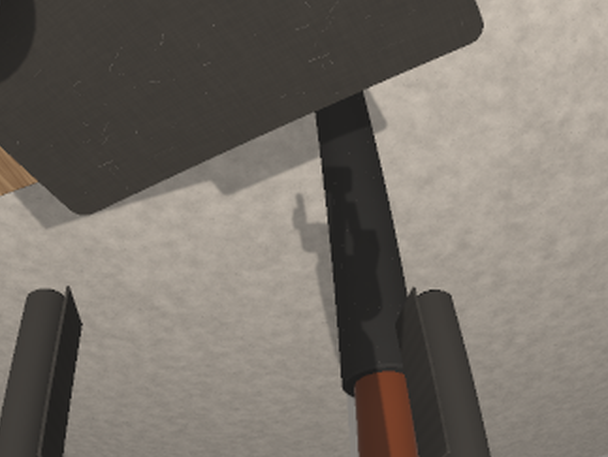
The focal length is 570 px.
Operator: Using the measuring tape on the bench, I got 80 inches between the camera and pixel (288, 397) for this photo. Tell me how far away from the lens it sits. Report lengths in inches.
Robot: 80 inches.
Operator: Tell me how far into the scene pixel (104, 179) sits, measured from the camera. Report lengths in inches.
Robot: ~12.5 inches.
